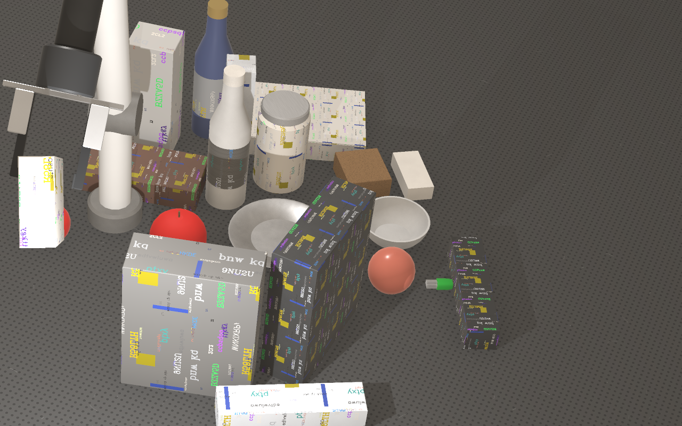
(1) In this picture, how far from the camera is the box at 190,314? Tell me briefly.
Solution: 1.75 m.
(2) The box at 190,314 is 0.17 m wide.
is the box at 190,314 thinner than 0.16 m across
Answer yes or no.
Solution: No.
